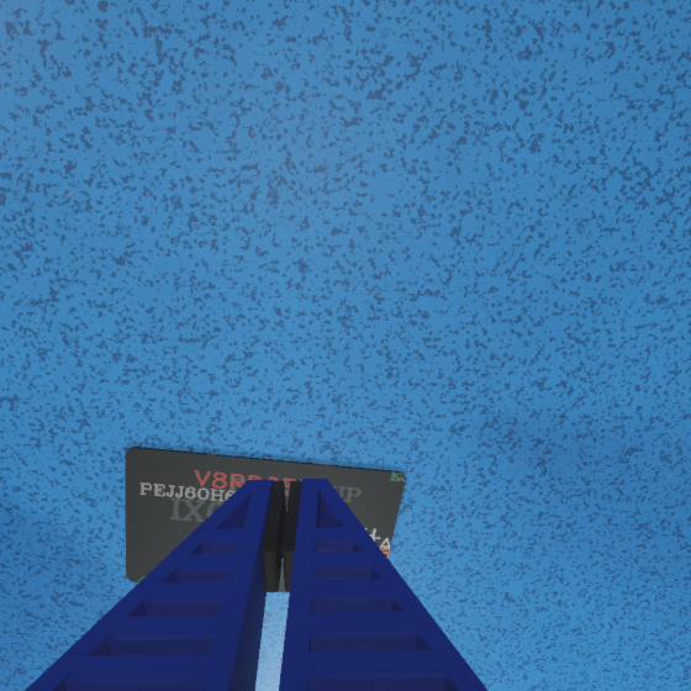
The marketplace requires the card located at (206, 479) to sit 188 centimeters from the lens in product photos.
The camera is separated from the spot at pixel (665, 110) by 14.2 centimeters.
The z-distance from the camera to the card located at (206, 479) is 17.9 centimeters.
